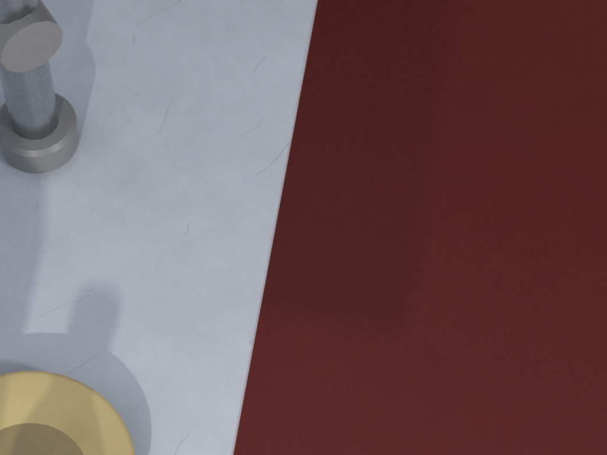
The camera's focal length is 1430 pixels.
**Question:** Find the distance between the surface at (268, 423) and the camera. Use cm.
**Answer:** 204.7 cm

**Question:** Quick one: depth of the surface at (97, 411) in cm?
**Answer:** 115 cm

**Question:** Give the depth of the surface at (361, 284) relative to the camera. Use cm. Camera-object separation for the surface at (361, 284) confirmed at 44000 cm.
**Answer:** 44000 cm can't be right. It looks like about 216.8 cm.

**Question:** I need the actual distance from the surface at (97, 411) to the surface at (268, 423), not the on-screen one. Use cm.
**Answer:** 91.4 cm

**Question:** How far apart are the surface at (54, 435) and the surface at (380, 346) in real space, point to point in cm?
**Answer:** 101.5 cm

